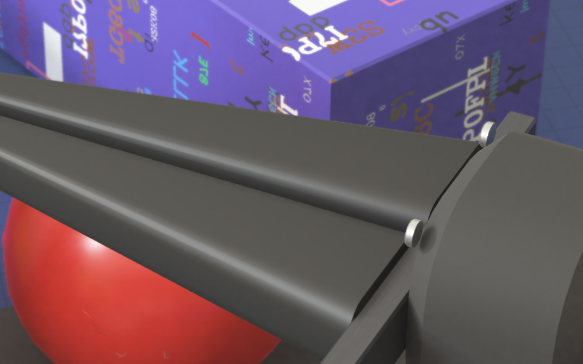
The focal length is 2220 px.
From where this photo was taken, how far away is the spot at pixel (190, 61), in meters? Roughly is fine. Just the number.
0.61
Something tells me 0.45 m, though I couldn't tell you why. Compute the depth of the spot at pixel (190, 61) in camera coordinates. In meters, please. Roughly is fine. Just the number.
0.61
